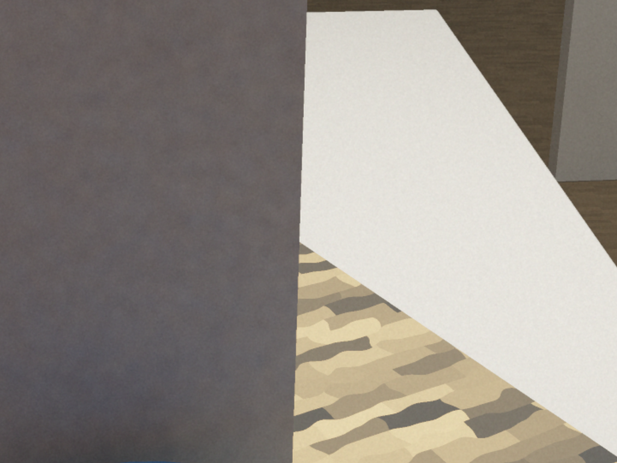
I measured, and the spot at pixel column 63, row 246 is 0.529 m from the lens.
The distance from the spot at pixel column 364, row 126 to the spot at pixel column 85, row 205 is 0.46 m.
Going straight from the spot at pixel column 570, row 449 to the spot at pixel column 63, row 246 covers 0.241 m.
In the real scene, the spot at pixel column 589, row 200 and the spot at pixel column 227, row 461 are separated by 2.305 m, point to point.
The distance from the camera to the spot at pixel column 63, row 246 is 0.529 m.
